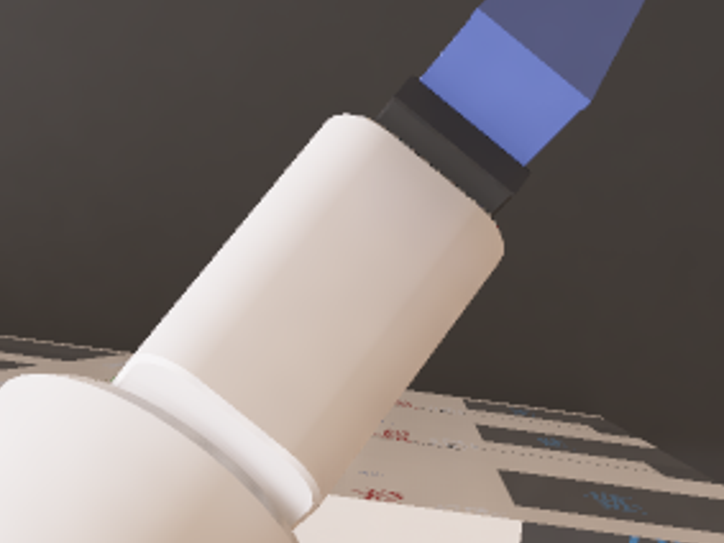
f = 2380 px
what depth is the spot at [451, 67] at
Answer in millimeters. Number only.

356

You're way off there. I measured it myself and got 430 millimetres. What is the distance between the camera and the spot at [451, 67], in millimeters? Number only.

430

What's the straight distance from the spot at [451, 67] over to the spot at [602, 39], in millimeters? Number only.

28

